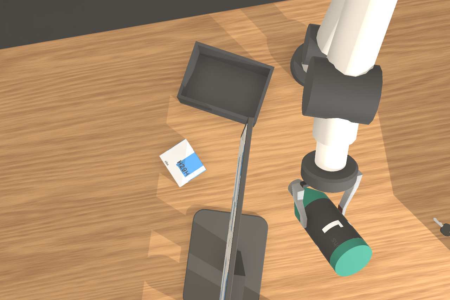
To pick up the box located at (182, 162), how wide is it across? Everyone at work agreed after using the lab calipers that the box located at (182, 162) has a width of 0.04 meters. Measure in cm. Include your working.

Real span = 4.0 cm (as stated)
So the width is 4.0 cm.
